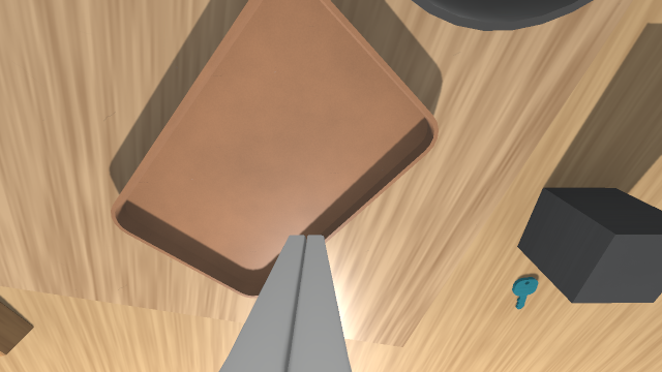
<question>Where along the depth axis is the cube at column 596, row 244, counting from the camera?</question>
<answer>I'd say 16.3 centimeters.</answer>
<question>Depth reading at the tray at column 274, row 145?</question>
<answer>Maybe 17.5 centimeters.</answer>
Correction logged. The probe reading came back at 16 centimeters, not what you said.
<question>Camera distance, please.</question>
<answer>The camera is 16 centimeters from the tray at column 274, row 145.</answer>
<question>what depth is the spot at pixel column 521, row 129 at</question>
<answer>The depth is 16.4 centimeters.</answer>
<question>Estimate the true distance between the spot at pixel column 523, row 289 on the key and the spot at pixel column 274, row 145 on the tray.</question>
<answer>Straight line: 23.4 centimeters.</answer>
